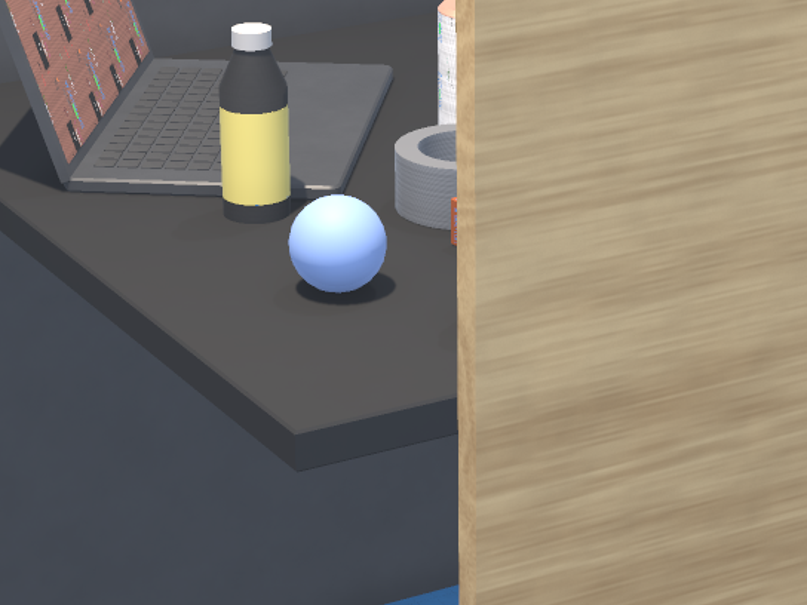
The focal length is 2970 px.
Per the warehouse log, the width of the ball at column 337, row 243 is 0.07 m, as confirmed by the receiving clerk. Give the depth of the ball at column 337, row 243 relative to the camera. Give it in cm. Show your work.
True span = 7.0 cm (from the question)
Edge pixels: (290, 243), (384, 243)
Span in the image = 384 − 290 = 94 px
Distance = focal length × true span ÷ span in the image = 2970 × 7.0 ÷ 94 = 221.2 cm
